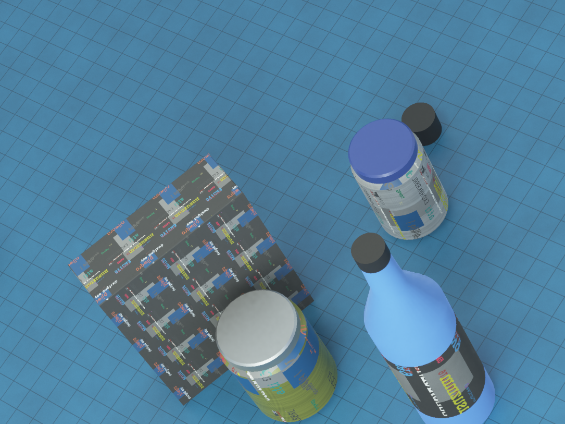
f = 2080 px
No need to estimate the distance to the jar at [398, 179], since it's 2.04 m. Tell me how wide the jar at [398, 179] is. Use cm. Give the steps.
Depth = 204.0 cm, as given
Edges: (365, 195), (430, 162)
Size in the image = √((430 − 365)² + (195 − 162)²) = 73 px
Physical size = depth × size in the image / focal length = 204.0 × 73 / 2080 = 7.2 cm
